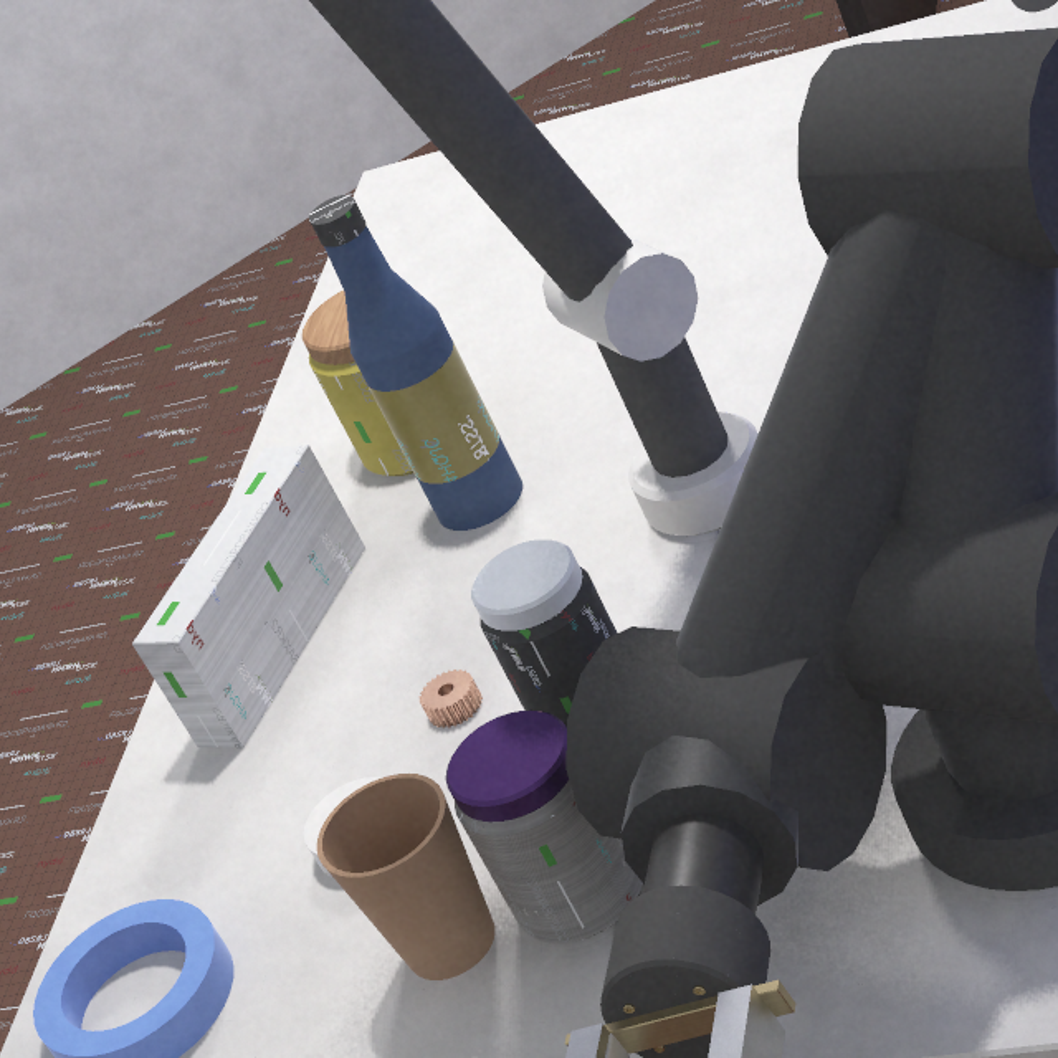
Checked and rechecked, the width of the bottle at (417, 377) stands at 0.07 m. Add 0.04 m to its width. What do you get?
0.11 m
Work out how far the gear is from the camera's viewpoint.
Roughly 1.73 m
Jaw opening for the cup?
Roughly 0.07 m
